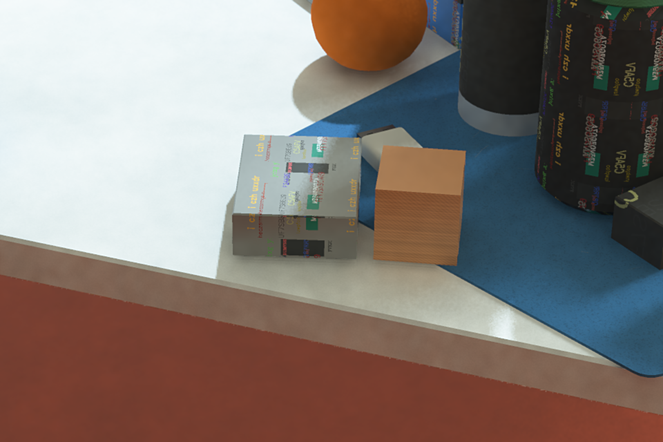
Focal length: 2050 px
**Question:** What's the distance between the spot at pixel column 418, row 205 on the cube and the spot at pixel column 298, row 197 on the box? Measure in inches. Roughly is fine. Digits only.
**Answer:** 3

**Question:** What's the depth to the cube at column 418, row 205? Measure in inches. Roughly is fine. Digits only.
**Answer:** 43

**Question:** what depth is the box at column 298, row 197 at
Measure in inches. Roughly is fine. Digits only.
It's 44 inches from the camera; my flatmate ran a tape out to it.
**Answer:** 44

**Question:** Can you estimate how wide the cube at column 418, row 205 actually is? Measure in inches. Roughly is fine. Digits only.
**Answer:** 2

